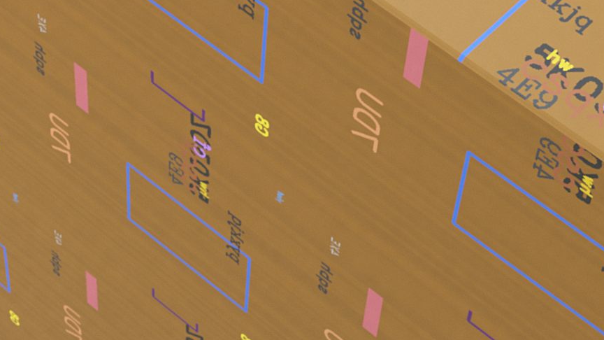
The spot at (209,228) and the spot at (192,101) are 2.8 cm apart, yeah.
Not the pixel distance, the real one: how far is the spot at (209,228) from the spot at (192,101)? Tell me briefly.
2.8 cm
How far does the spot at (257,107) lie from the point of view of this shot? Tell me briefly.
The camera is 26.6 cm from the spot at (257,107).
